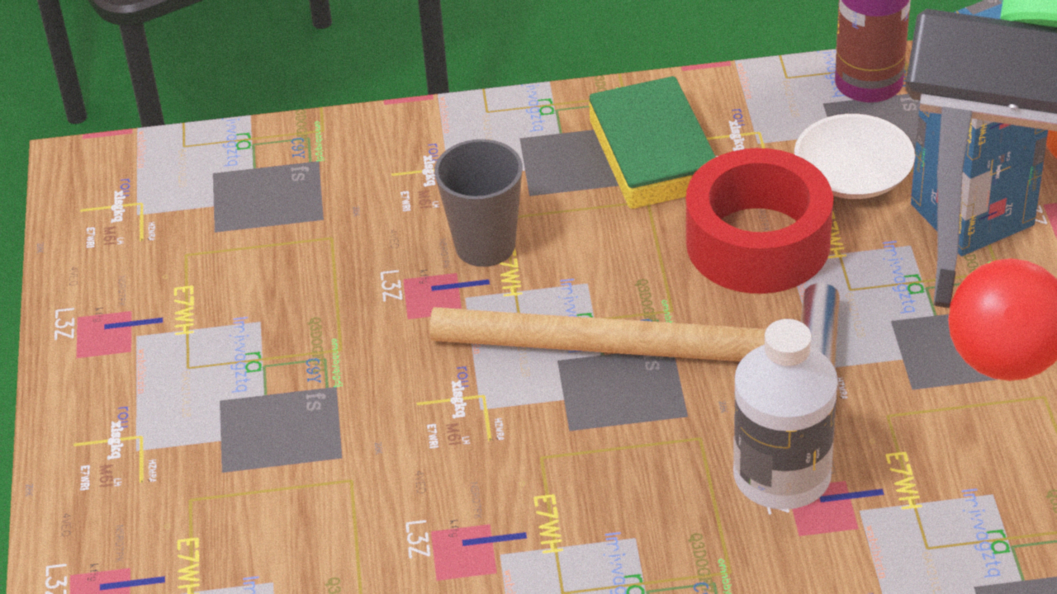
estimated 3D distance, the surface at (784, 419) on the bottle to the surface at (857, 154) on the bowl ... 0.38 meters
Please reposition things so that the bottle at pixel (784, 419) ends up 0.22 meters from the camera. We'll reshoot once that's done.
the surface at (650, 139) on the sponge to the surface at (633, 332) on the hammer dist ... 0.2 meters
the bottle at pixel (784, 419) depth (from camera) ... 1.55 meters
